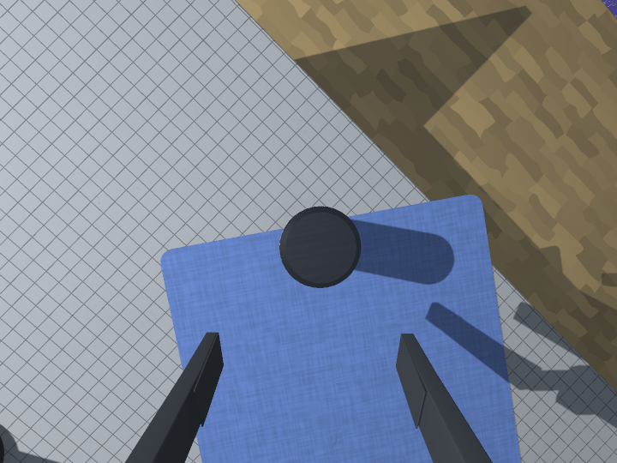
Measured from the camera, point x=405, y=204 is 324 mm away.
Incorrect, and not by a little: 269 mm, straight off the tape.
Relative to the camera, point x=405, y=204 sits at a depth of 269 mm.
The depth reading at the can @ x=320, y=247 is 151 mm.
